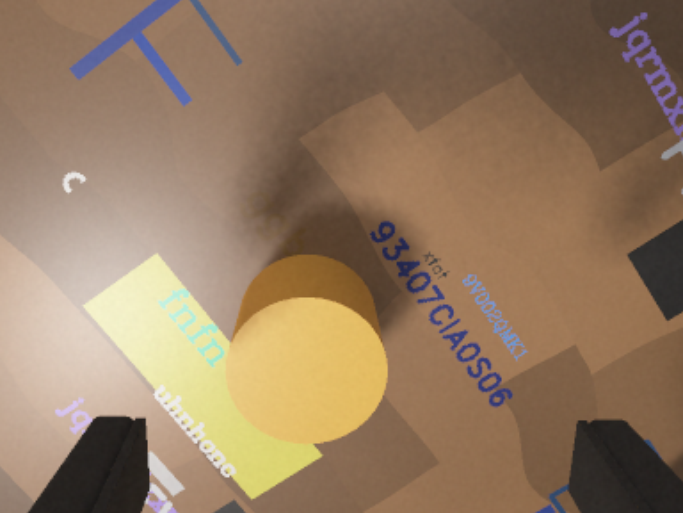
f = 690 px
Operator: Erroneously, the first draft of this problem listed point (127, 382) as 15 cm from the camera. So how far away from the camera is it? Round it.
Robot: 19 cm
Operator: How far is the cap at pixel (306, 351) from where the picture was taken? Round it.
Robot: 16 cm
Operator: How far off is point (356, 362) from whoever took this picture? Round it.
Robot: 16 cm
